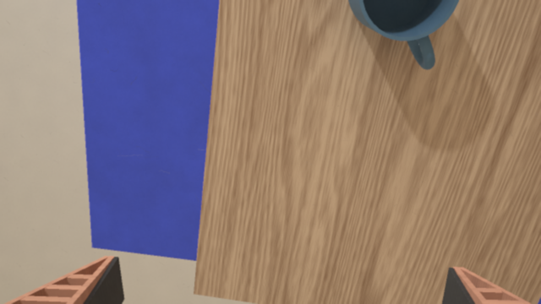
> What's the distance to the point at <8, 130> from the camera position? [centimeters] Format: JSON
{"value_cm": 138}
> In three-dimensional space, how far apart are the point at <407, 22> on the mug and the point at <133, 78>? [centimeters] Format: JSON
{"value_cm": 29}
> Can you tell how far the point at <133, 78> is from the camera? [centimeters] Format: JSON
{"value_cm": 44.6}
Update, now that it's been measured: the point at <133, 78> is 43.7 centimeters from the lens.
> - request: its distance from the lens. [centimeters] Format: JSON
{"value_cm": 43.7}
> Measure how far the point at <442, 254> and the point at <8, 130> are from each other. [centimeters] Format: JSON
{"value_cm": 138.7}
